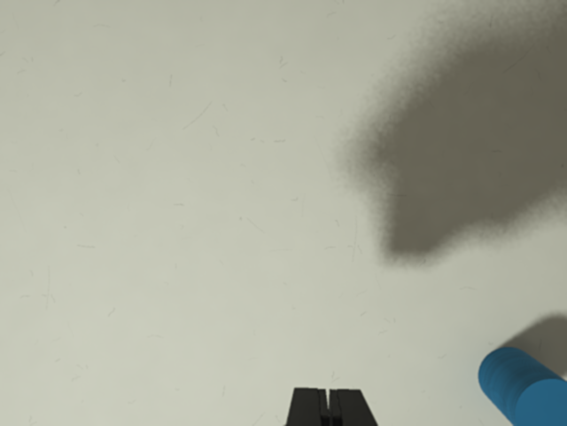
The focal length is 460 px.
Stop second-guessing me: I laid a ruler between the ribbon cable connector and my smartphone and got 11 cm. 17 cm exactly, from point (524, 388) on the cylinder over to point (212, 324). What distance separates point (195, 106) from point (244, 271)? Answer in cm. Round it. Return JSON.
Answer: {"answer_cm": 10}
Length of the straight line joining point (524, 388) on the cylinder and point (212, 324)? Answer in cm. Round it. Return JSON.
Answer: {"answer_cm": 17}
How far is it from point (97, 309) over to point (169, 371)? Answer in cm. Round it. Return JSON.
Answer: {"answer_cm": 6}
